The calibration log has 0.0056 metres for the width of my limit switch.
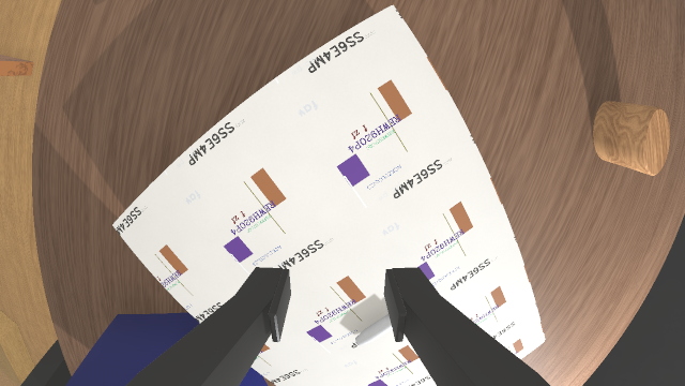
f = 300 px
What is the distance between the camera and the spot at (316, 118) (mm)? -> Roughly 110 mm
